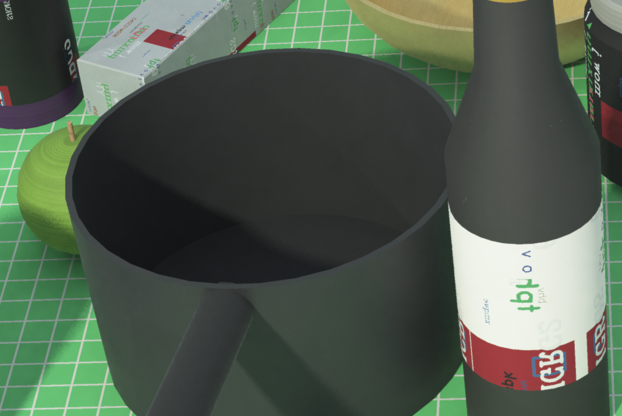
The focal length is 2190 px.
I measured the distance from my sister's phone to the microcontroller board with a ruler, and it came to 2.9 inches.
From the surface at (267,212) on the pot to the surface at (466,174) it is 9.1 inches.
